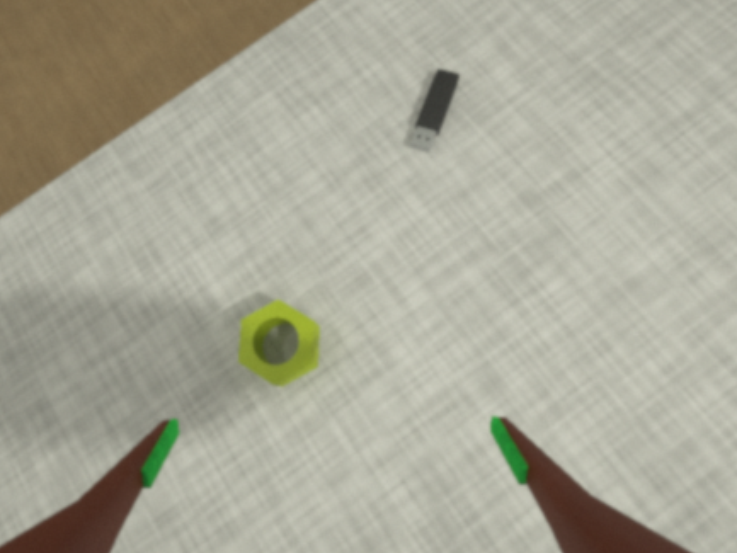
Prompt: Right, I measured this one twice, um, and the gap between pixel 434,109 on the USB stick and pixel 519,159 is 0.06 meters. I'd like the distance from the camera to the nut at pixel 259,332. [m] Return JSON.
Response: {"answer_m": 0.292}

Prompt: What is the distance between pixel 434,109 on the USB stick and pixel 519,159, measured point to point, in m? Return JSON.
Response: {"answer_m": 0.06}

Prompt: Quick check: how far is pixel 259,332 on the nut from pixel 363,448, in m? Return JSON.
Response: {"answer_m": 0.087}

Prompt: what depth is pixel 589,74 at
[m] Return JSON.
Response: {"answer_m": 0.333}

